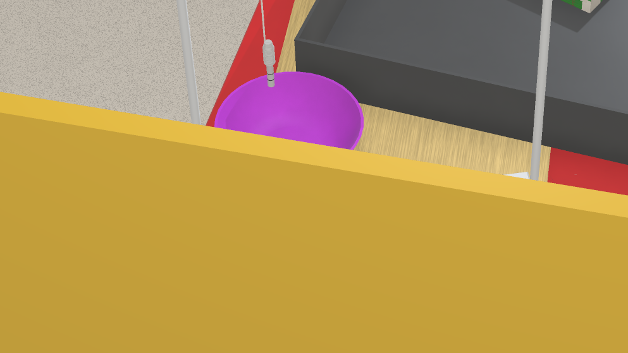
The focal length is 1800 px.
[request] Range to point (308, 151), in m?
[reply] About 1.3 metres
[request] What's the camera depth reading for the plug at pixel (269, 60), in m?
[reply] About 1.6 metres
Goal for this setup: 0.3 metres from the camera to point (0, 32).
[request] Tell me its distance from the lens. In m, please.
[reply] About 3.5 metres
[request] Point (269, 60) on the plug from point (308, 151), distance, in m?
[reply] About 0.4 metres
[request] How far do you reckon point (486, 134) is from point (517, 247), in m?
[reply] About 0.7 metres
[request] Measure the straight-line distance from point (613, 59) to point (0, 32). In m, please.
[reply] About 1.7 metres
